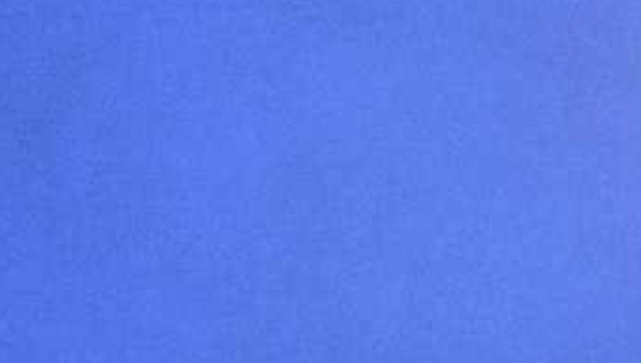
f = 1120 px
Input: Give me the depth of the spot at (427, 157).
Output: 7 inches
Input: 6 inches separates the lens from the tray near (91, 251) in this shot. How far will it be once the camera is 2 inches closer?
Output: 4 inches
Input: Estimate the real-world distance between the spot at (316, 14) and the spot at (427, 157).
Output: 1 inch
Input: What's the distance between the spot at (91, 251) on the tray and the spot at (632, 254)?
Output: 3 inches
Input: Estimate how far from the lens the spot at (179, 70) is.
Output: 7 inches
